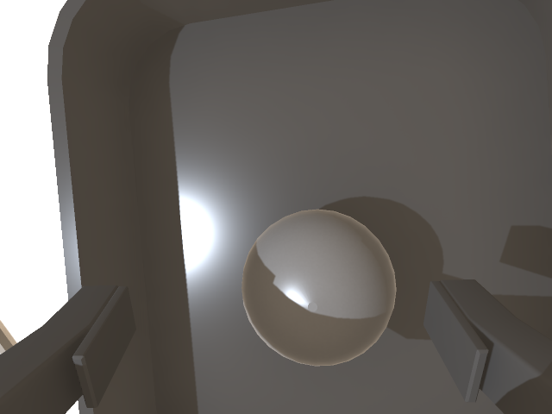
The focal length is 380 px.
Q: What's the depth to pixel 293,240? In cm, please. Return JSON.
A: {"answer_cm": 12.3}
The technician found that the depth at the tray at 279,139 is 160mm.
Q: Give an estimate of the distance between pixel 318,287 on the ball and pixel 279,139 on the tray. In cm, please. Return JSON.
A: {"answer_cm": 7.5}
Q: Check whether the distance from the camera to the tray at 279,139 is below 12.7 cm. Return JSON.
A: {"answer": false}
